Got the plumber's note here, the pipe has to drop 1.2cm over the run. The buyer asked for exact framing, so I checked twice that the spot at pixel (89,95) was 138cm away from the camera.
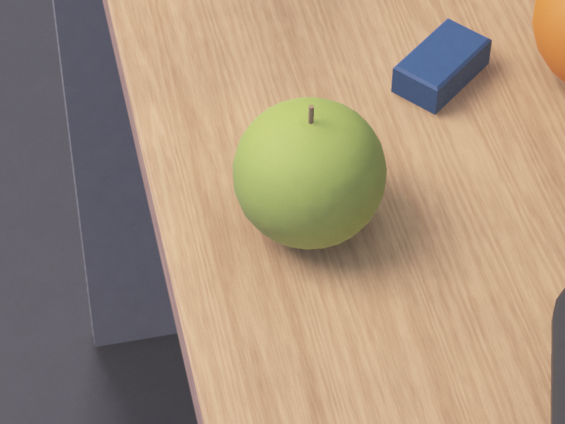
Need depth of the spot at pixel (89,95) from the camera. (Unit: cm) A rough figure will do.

138

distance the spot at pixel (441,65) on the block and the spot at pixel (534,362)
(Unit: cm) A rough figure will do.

16

